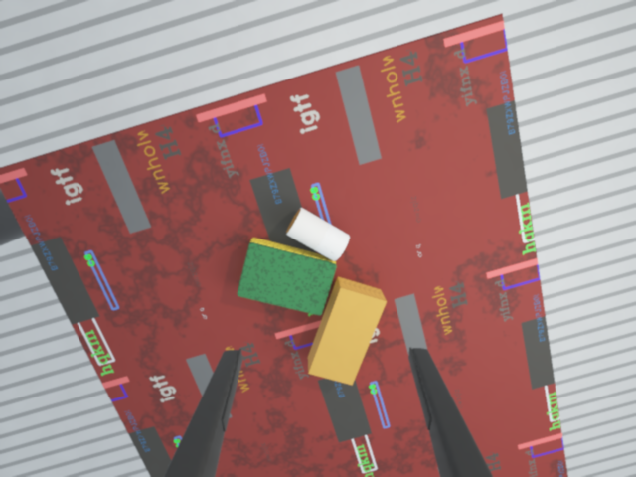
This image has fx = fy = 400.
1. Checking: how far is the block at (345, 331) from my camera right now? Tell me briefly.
Looks like 452 millimetres.
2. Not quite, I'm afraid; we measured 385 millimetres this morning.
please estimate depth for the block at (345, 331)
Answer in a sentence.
No need to estimate: it's 385 millimetres.
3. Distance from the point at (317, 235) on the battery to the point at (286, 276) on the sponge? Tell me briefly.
Straight line: 51 millimetres.
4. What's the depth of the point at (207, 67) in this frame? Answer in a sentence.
The camera is 883 millimetres from the point at (207, 67).
